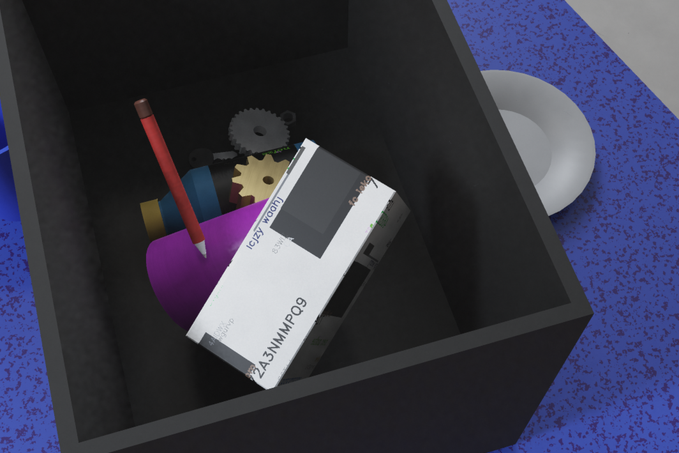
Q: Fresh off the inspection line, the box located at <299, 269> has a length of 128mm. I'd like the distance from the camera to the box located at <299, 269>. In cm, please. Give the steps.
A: Physical span ≈ 12.8 cm (as stated)
Edge pixels: (238, 371), (360, 170)
Apparent span = sqrt((360 - 238)^2 + (371 - 170)^2) = 235 px
Focal length ≈ 930 px
Depth = focal length * physical span / apparent span = 930 * 12.8 / 235 = 50.7 cm
